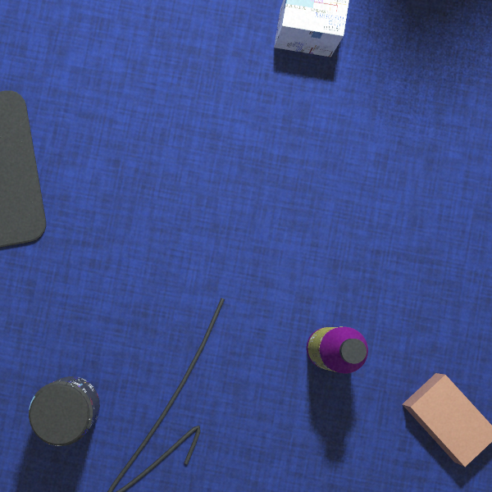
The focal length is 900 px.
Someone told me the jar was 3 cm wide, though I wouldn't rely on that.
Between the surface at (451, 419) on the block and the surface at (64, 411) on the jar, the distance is 52 cm.
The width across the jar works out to 8 cm.
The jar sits 111 cm from the camera.
